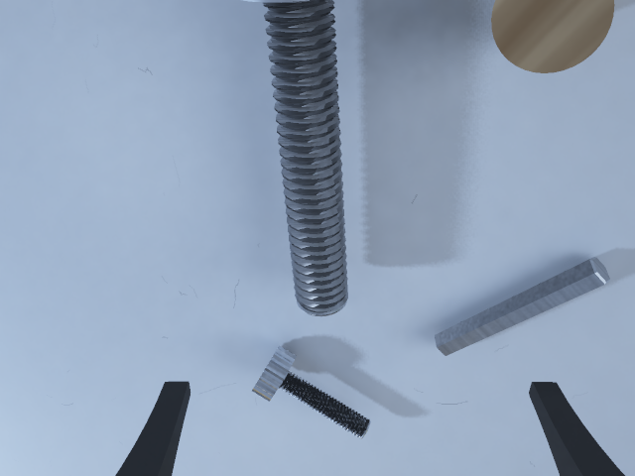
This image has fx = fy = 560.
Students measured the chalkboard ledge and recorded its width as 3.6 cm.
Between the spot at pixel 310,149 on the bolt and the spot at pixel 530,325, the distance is 8.6 cm.
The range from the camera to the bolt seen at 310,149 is 13.2 cm.
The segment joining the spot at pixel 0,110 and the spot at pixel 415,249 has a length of 15.2 cm.
